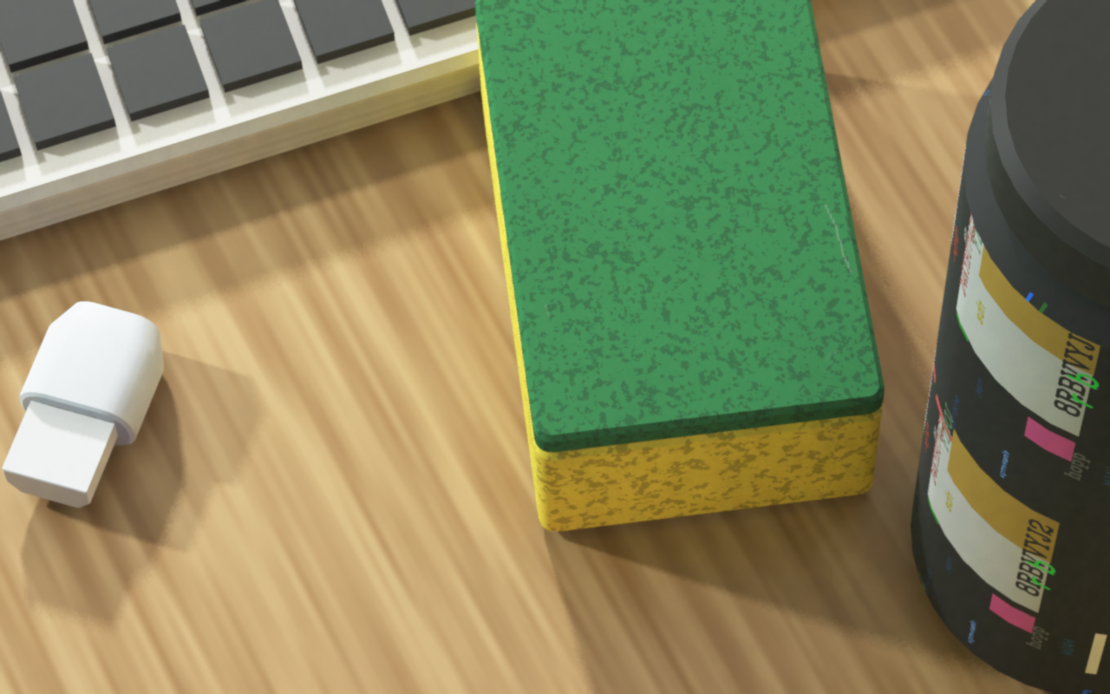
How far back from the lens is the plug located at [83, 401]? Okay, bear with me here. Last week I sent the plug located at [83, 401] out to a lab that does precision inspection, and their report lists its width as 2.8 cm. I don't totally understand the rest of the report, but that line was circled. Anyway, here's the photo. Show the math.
Physical size = 2.8 cm (as stated)
Edges: (26, 381), (139, 427)
Size in the image = √((139 − 26)² + (427 − 381)²) = 122 px
Focal length ≈ 3650 px
Distance = focal length × physical size / size in the image = 3650 × 2.8 / 122 = 83.8 cm
